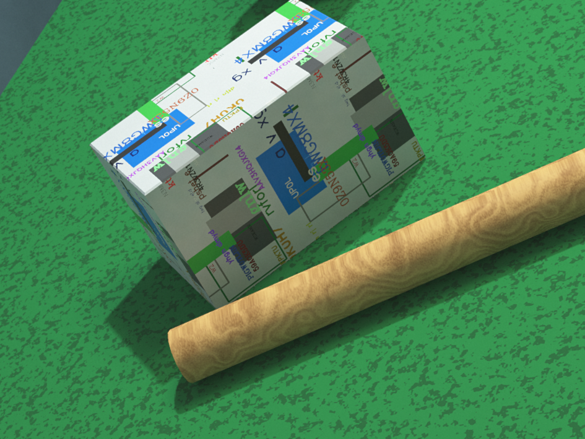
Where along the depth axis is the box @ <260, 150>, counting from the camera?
773 millimeters.
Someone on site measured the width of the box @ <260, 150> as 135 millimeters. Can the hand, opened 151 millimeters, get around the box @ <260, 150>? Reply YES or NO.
YES.
